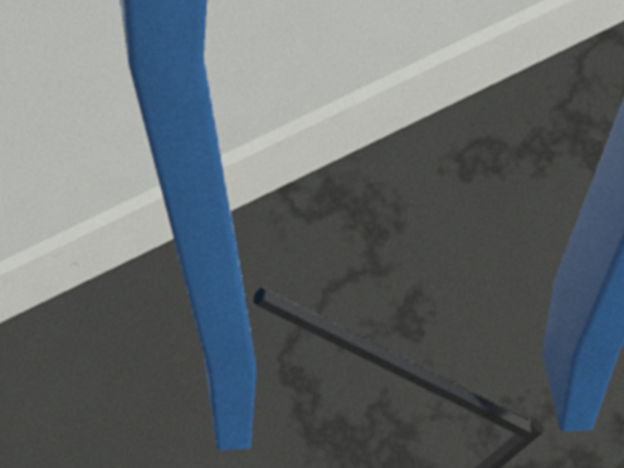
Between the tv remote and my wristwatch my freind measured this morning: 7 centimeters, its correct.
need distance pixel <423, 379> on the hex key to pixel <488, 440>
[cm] 108 centimeters
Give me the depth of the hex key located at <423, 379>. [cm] 52 centimeters
